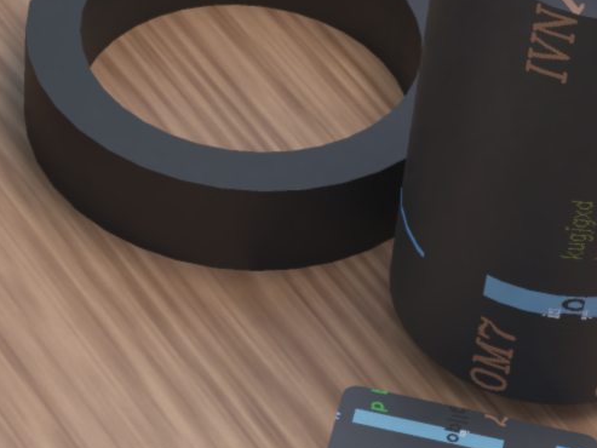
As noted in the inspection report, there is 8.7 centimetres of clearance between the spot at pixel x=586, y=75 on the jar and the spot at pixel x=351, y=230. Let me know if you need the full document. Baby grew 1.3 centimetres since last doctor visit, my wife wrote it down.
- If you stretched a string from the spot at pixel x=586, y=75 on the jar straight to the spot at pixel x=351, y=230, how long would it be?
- 8.7 centimetres, as you mentioned.
